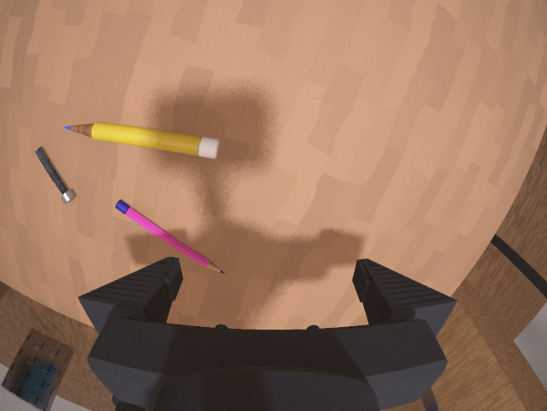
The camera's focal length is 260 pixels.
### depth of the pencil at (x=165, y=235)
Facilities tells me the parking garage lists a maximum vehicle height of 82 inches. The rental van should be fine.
Approximately 7.5 inches.

